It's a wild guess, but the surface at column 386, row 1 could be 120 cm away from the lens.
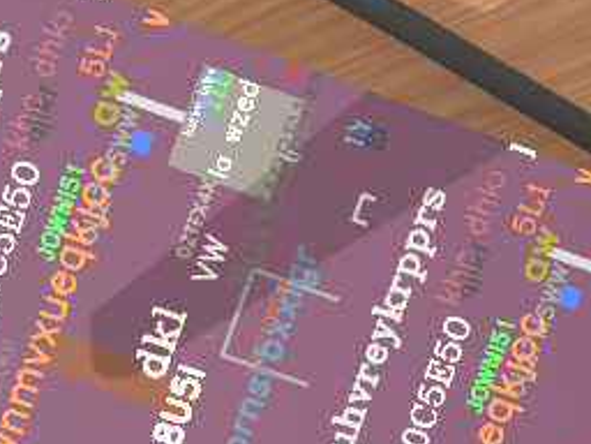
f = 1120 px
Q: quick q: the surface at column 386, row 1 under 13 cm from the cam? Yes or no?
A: No.
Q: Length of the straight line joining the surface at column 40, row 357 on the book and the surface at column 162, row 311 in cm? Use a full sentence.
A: In the real scene, the surface at column 40, row 357 on the book and the surface at column 162, row 311 are separated by 2 cm, point to point.
